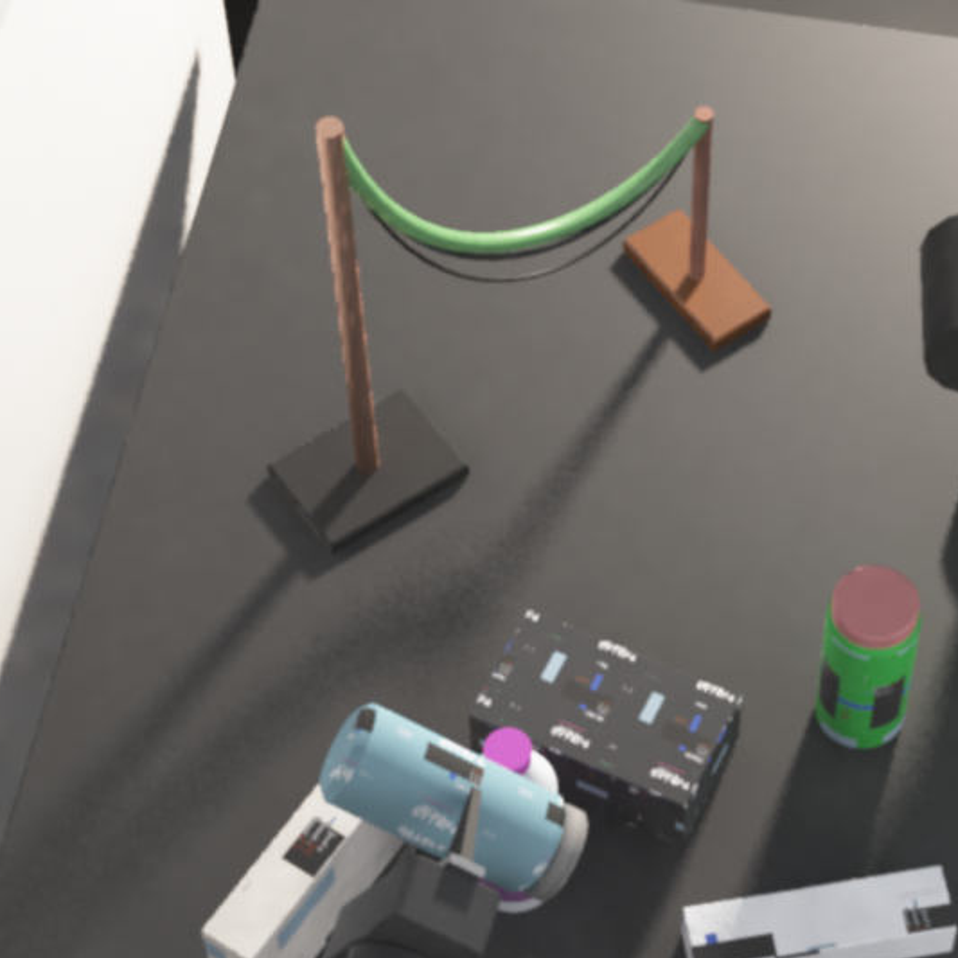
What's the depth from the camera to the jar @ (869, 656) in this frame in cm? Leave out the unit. 203
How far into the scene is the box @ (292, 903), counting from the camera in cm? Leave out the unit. 196
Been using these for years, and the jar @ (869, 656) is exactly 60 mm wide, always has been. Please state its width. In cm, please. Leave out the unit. 6
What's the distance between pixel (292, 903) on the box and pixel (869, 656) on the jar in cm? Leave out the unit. 39
